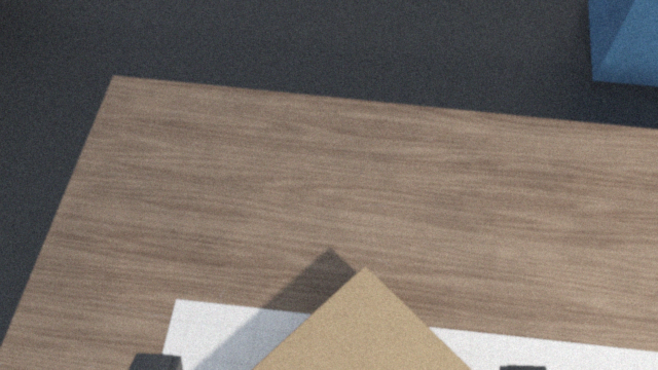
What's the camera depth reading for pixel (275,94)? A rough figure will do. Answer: 57 cm
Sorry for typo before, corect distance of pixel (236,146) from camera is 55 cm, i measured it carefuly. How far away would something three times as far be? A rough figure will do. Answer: 165 cm
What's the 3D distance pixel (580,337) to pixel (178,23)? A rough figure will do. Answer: 140 cm
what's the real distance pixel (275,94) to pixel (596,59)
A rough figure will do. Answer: 110 cm
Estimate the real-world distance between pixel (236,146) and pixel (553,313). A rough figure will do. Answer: 30 cm
